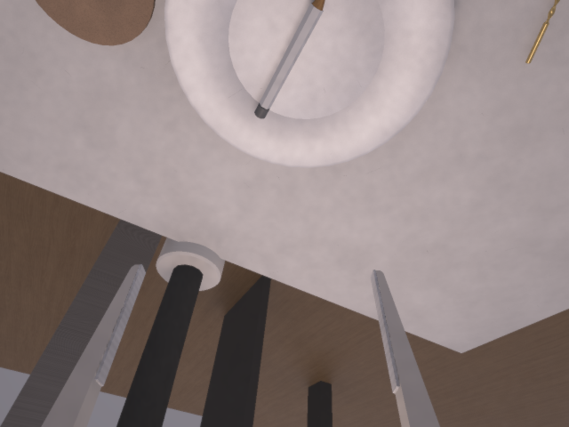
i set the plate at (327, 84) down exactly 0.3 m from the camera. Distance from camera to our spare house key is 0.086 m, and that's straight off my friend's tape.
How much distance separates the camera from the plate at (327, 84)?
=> The camera is 0.3 m from the plate at (327, 84).
